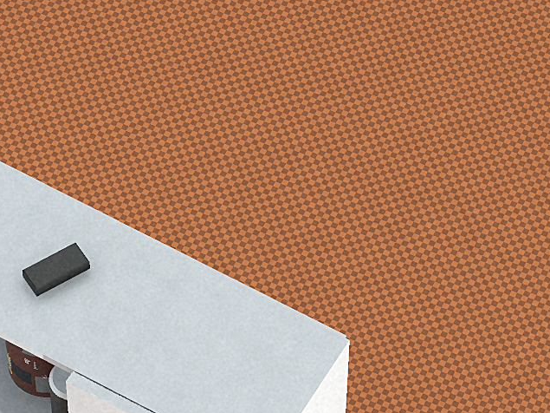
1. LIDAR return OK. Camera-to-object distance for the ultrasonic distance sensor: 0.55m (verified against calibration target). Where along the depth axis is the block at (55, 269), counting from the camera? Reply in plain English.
About 3.84m from the camera.
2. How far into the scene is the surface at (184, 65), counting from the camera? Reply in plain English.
Looks like 5.67m.
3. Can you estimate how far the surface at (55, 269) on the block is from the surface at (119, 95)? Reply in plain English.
Just about 1.81m.
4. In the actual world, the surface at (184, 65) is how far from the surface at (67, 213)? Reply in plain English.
About 1.79m, straight-line.
